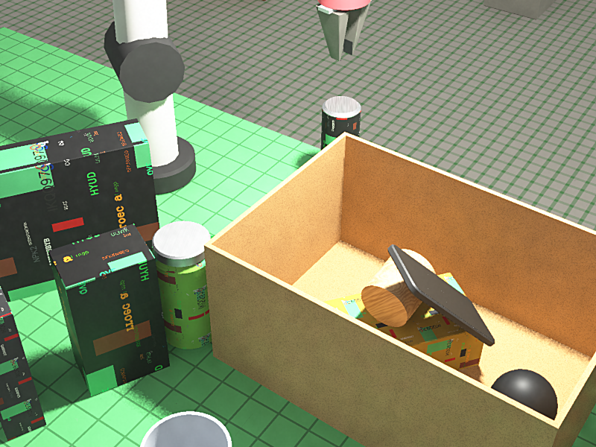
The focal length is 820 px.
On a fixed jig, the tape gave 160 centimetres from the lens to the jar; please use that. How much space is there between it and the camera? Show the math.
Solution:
Depth ≈ 160.0 cm (given)
No estimate is needed, so the answer is 160.0 cm.
